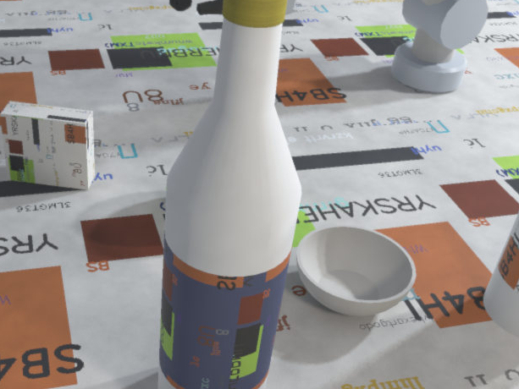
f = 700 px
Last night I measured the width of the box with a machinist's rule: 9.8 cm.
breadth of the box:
9.8 cm
